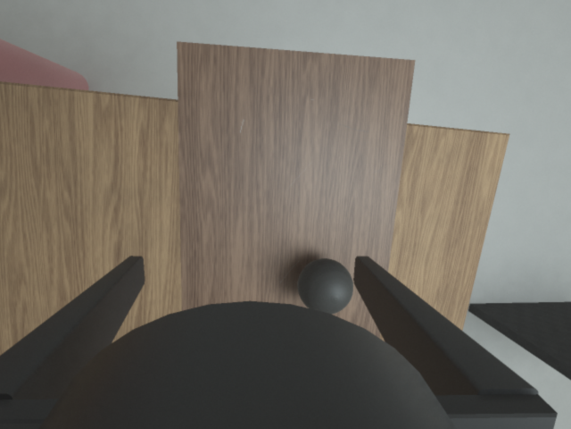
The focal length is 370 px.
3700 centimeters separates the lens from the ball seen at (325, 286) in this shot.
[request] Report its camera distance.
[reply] About 34.8 centimeters, going by the photo. Is 3700 centimeters a typo?
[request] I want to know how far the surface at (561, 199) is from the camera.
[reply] About 162 centimeters.
